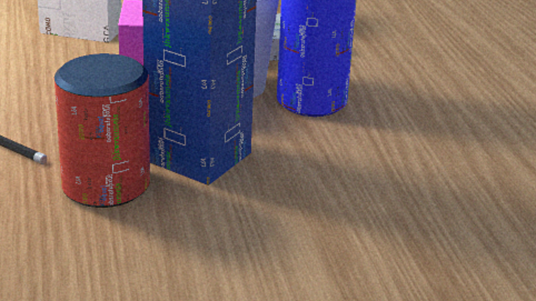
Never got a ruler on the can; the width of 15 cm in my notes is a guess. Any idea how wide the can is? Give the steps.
Depth ≈ 73.4 cm
Edges: (58, 131), (148, 129)
Apparent span = √((148 - 58)² + (131 - 129)²) = 90 px
Focal length ≈ 910 px
Real span = depth × apparent span / focal length = 73.4 × 90 / 910 = 7.3 cm
